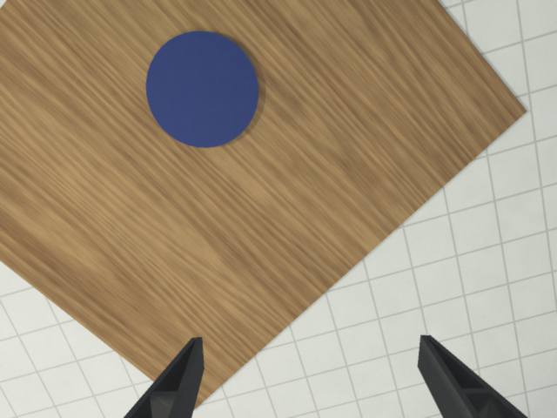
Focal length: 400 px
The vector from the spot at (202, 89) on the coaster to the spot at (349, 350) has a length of 11 inches.
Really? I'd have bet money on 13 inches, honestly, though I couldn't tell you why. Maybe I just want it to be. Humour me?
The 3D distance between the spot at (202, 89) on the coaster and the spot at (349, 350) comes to 11 inches.
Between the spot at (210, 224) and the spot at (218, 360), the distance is 6 inches.
